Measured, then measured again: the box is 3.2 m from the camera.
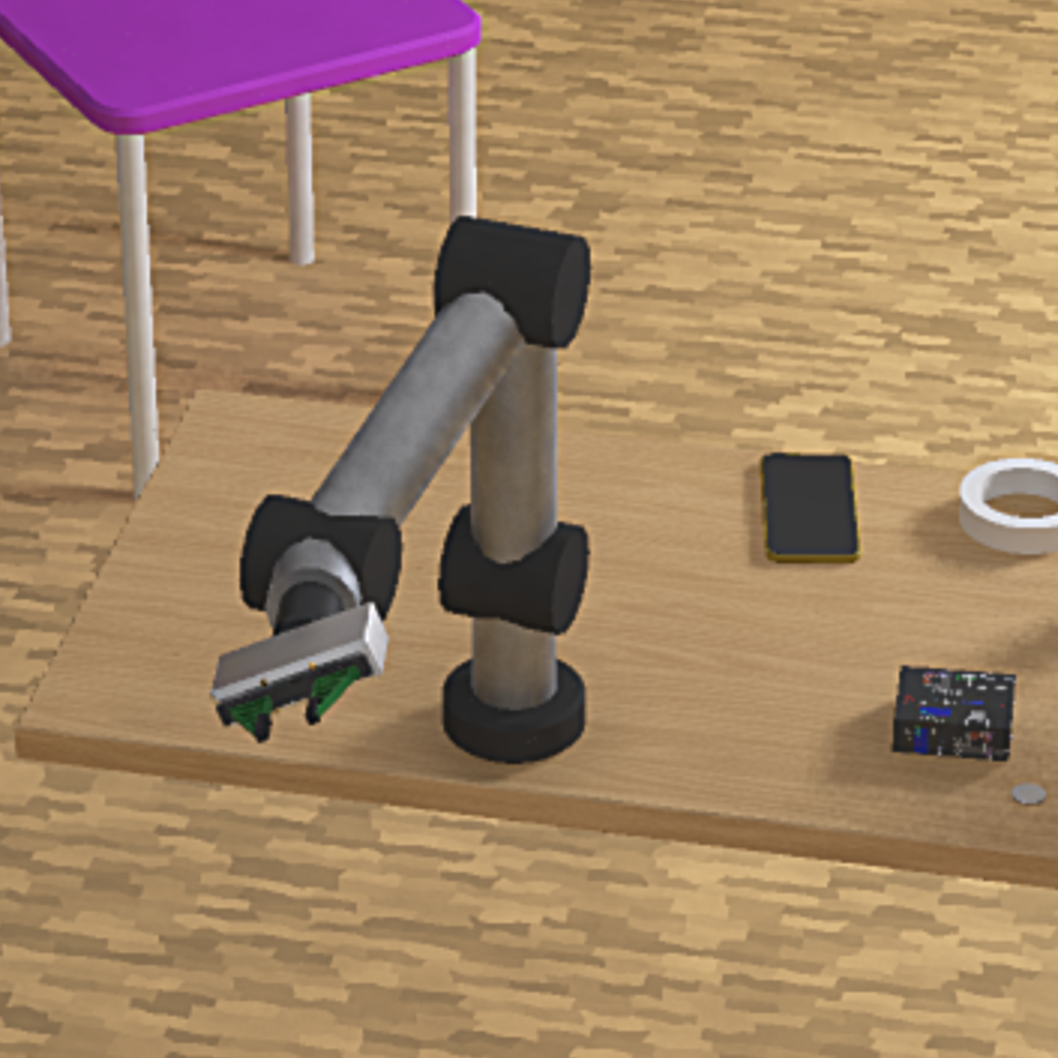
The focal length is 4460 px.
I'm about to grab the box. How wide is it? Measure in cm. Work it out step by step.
Distance: about 320.0 cm (from the question)
Edge pixels: (898, 708), (1011, 718)
Span in the image = sqrt((1011 - 898)^2 + (718 - 708)^2) = 113 px
Real span = distance * span in the image / focal length = 320.0 * 113 / 4460 = 8.1 cm
